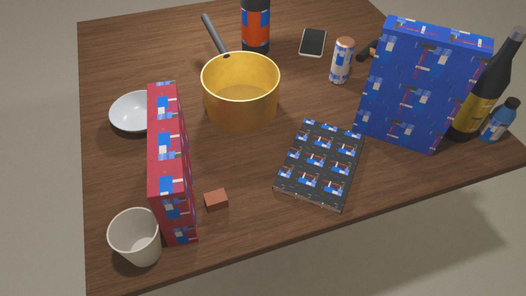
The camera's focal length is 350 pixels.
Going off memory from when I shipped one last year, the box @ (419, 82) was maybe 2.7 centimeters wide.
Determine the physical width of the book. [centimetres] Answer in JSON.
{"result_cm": 16}
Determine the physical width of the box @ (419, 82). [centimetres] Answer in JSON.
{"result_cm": 20.2}
